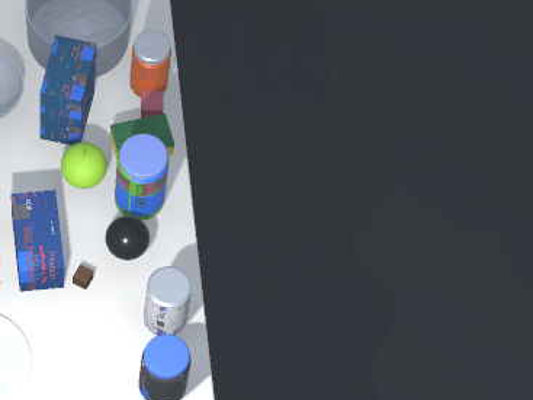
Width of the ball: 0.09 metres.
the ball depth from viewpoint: 4.07 metres.
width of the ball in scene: 0.09 metres.
